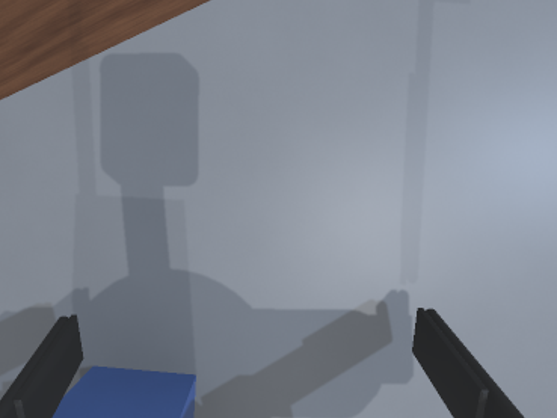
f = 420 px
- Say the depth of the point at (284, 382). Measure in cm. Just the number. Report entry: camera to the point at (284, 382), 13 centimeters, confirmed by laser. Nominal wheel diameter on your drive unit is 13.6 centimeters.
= 13
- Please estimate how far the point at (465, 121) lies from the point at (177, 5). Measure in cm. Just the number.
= 9
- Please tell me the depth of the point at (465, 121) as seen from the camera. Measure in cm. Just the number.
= 12.6
